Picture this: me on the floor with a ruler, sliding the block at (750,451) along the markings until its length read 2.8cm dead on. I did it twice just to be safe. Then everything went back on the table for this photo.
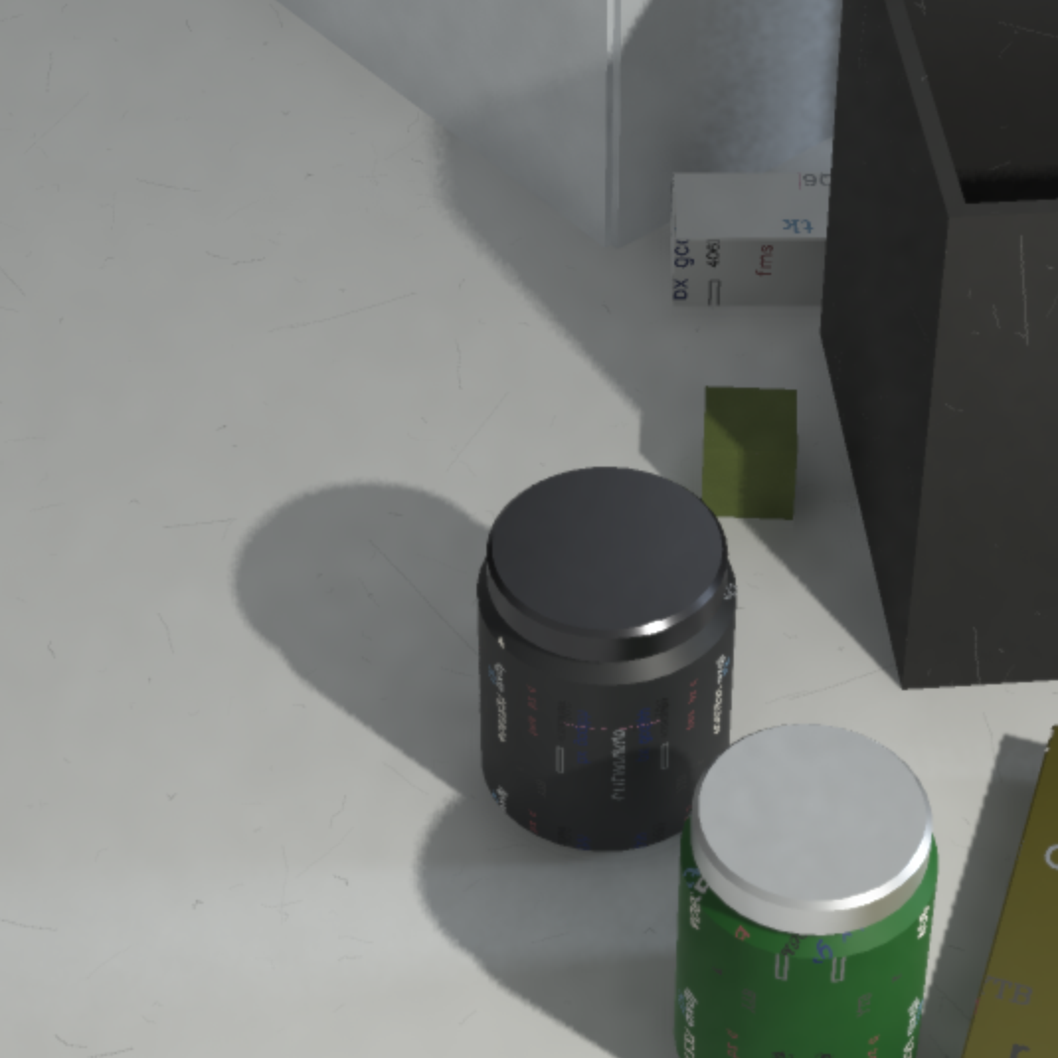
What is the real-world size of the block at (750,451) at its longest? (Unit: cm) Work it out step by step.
Real size = 2.8 cm (given)
No estimate is needed, so the answer is 2.8 cm.
